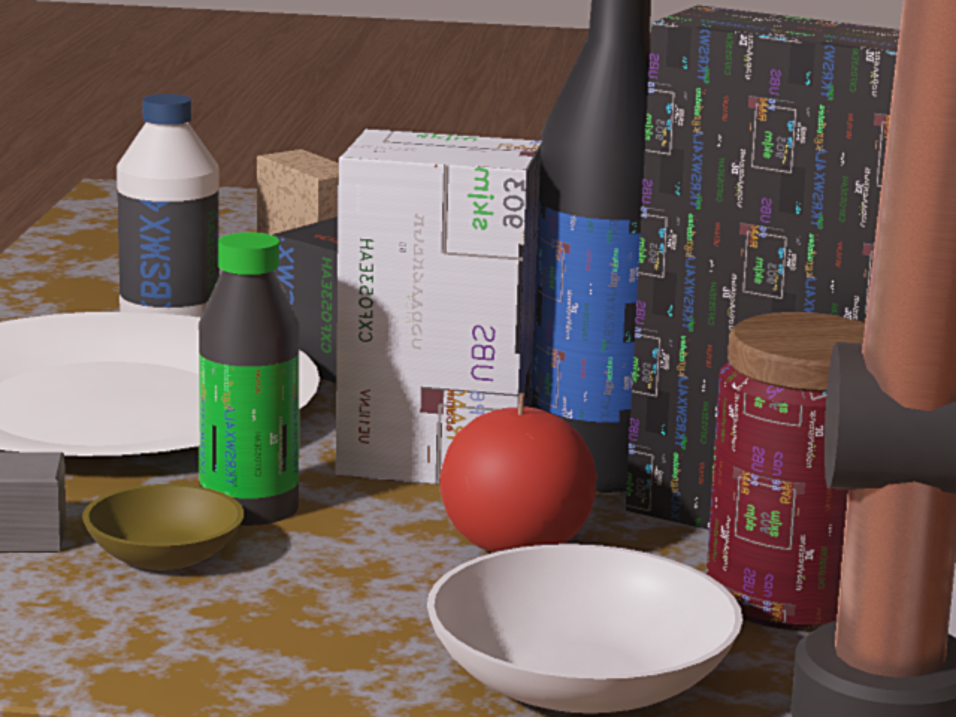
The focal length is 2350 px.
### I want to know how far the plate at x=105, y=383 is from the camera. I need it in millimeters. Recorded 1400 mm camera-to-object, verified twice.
1400 mm

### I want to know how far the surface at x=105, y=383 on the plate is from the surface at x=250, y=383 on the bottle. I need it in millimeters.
237 mm

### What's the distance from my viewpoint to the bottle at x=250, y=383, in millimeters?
1188 mm

